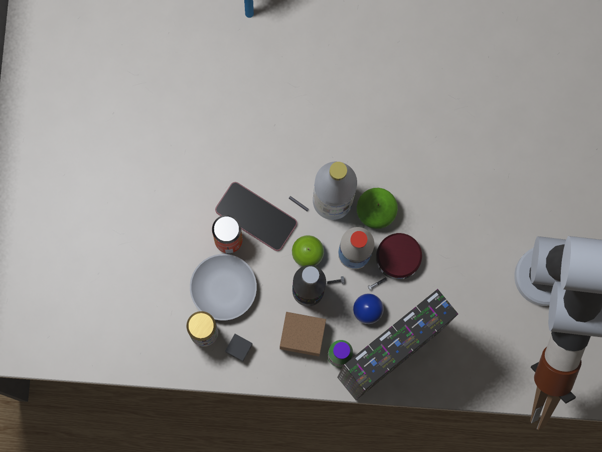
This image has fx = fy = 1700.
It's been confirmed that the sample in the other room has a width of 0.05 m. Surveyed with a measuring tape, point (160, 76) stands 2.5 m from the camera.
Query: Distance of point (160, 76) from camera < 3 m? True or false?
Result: true
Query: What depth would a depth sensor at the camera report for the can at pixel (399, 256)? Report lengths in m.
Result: 2.44 m
